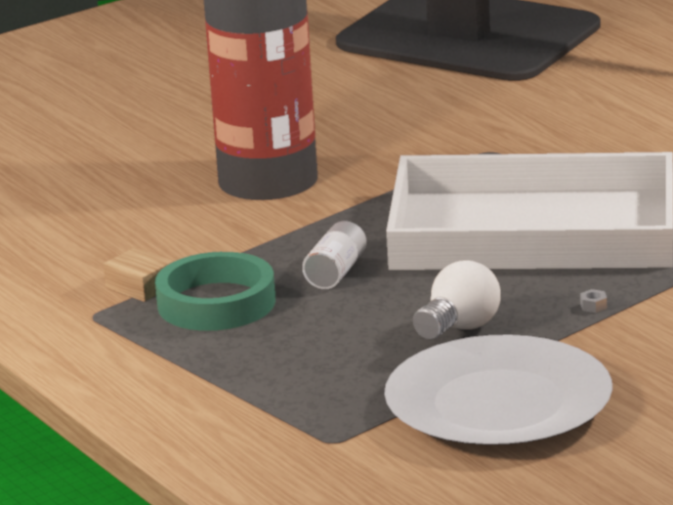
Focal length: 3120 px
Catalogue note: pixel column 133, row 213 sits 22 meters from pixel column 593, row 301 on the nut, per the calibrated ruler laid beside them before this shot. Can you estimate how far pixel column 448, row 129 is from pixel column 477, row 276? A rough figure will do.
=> 0.4 meters
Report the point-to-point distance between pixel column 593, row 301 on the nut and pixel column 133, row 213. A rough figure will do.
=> It looks closer to 0.4 meters, so I'd double-check that 22 meters.
